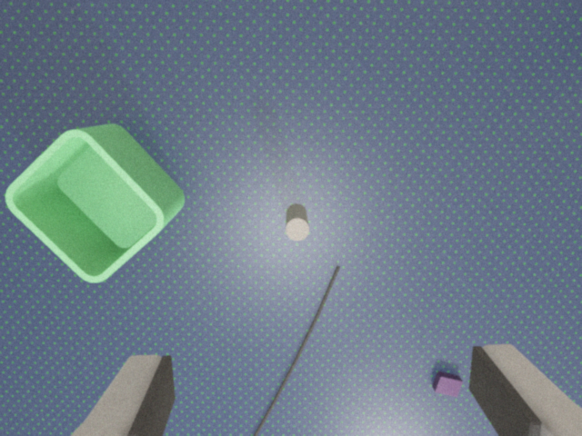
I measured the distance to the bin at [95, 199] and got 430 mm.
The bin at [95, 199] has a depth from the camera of 430 mm.
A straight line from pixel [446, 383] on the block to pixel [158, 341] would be 295 mm long.
